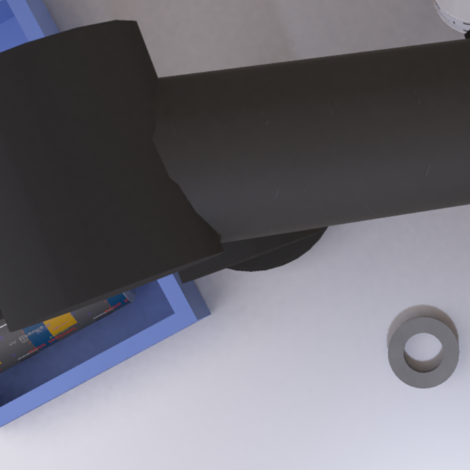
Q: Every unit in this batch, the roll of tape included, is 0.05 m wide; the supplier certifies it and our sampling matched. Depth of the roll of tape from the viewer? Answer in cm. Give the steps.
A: Actual size = 5.0 cm (your figure)
Edges: (388, 352), (458, 352)
Apparent size = 458 - 388 = 70 px
Focal length ≈ 1800 px
Depth = focal length · actual size / apparent size = 1800 · 5.0 / 70 = 128.6 cm
